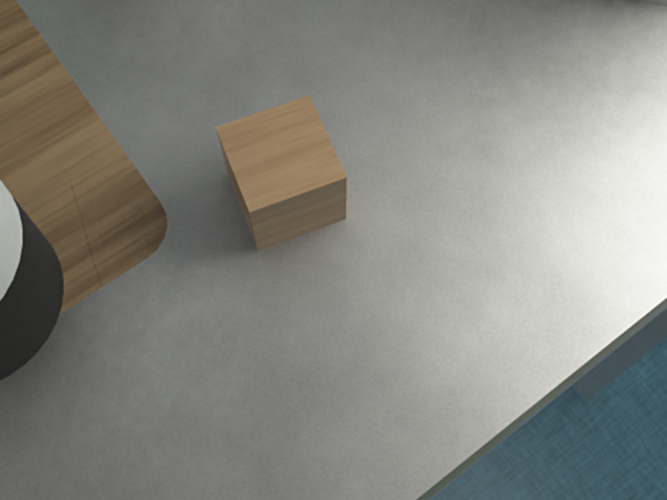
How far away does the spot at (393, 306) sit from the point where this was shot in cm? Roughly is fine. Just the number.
27

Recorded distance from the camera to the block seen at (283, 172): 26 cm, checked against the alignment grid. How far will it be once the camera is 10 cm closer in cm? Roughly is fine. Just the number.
16

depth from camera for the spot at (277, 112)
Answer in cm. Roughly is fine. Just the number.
27

